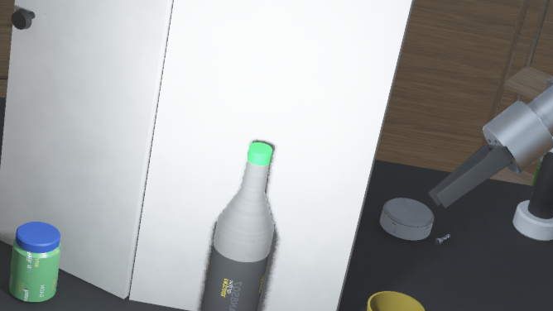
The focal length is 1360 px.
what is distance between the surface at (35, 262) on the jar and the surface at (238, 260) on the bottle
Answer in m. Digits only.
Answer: 0.28
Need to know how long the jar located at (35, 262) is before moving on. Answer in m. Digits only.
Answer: 0.11
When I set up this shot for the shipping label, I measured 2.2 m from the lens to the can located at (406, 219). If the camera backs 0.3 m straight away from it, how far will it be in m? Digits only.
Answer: 2.5
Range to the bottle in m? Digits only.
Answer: 1.79
